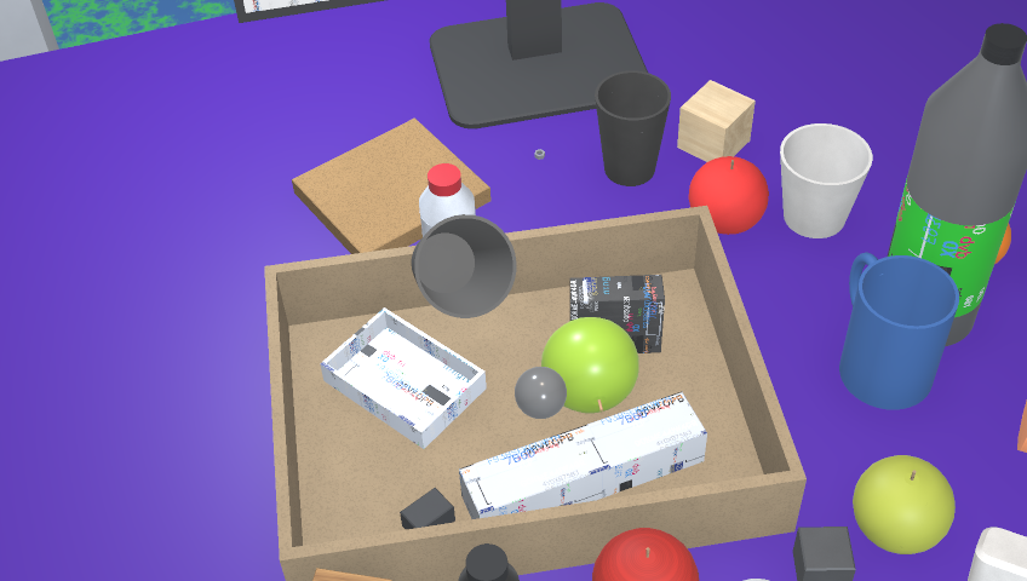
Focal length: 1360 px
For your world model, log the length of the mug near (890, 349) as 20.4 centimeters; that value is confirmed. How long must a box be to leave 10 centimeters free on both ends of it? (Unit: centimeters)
40.4 centimeters.

